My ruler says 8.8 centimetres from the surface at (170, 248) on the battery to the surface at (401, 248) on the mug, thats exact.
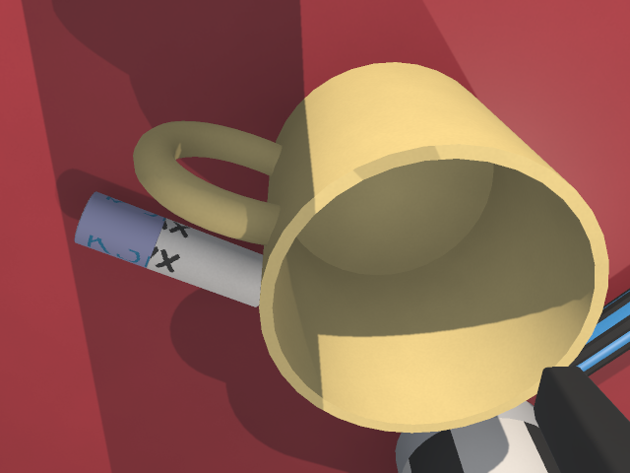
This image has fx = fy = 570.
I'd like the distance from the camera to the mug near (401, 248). 22.4 centimetres
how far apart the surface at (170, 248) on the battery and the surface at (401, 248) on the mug 8.8 centimetres
